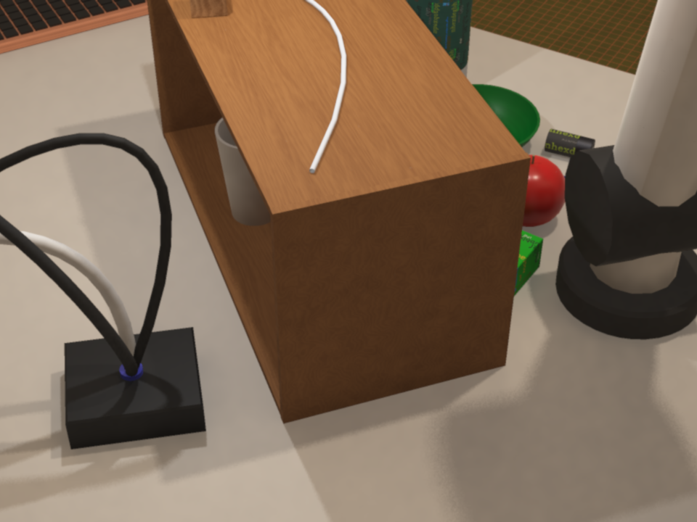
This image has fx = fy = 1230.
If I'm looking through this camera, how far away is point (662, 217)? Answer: 107.7 cm
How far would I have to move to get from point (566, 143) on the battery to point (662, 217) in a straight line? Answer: 29.3 cm
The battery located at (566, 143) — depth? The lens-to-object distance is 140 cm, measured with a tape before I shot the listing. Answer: 140 cm
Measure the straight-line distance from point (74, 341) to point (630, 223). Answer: 52 cm
